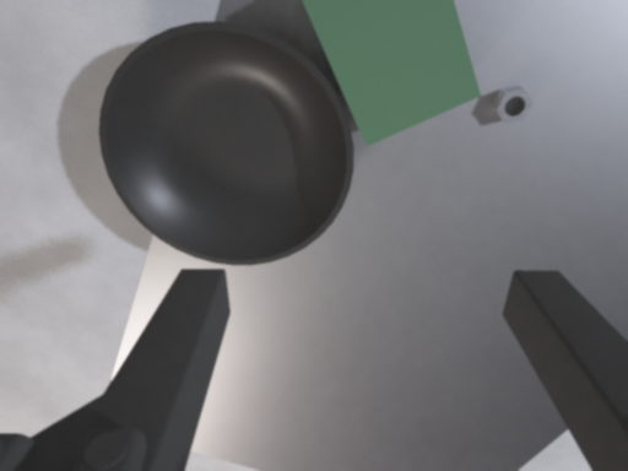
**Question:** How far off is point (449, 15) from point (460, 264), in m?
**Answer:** The vector from point (460, 264) to point (449, 15) has a length of 0.125 m.

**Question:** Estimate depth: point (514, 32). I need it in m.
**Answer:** Point (514, 32) sits 0.172 m from the camera.

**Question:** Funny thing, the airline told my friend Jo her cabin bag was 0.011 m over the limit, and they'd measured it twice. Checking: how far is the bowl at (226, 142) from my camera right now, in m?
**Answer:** The camera depth at the bowl at (226, 142) is 0.195 m.

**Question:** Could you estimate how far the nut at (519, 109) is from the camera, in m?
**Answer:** Measured from the camera, the nut at (519, 109) is 0.183 m away.

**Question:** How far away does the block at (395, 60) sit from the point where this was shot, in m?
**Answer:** The depth of the block at (395, 60) is 0.156 m.

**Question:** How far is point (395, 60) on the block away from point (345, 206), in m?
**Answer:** As the crow flies, point (395, 60) on the block to point (345, 206) is 0.077 m.

